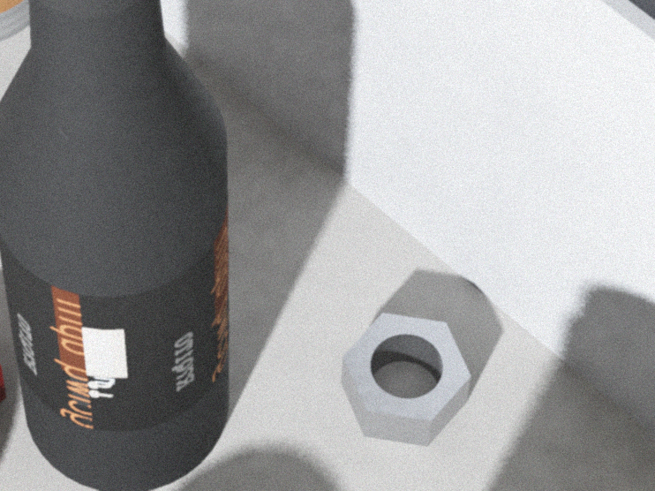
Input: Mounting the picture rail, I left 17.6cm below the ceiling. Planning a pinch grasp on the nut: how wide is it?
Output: about 3.7cm
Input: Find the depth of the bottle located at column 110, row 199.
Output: about 62.1cm
